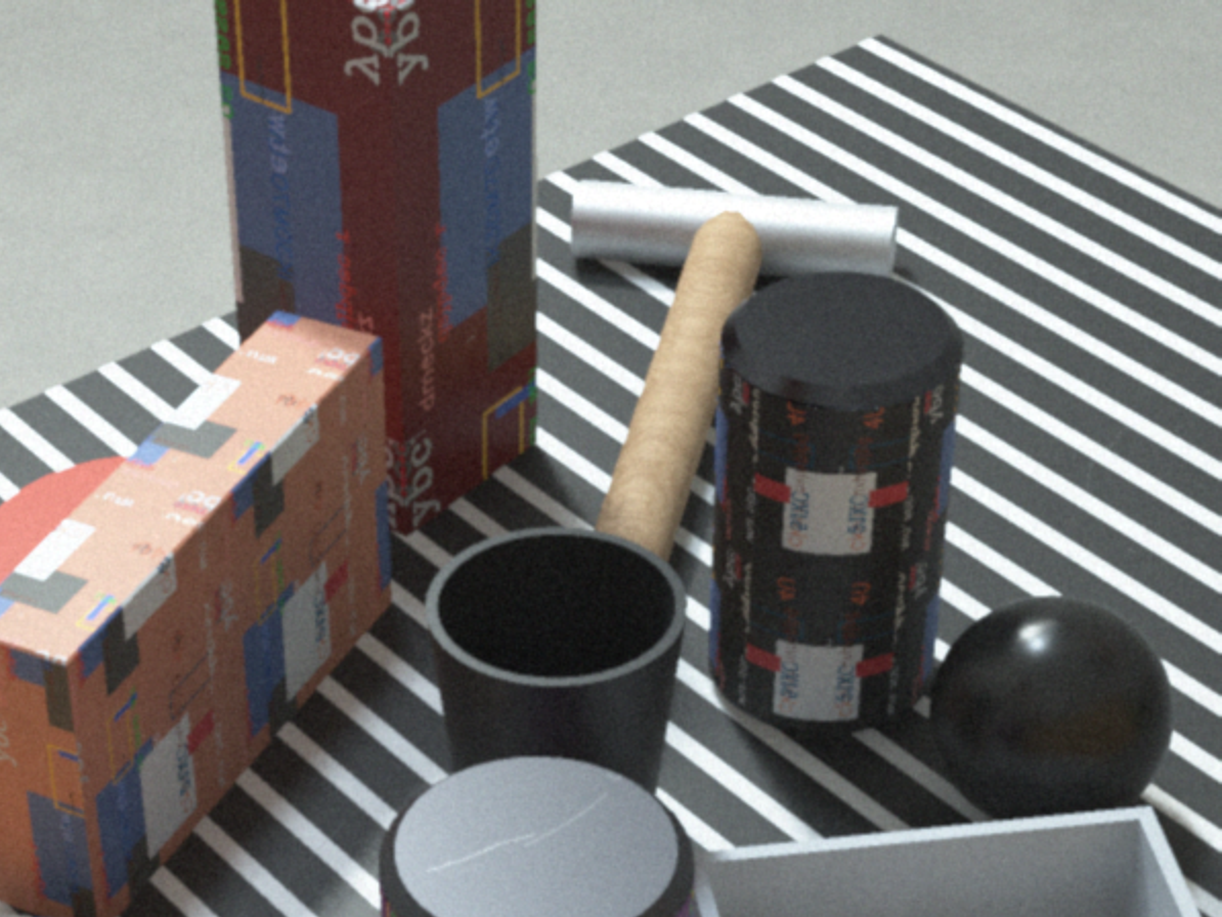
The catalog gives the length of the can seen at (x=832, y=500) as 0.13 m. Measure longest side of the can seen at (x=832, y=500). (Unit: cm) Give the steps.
Real size = 13.0 cm (from the question)
So the length is 13.0 cm.
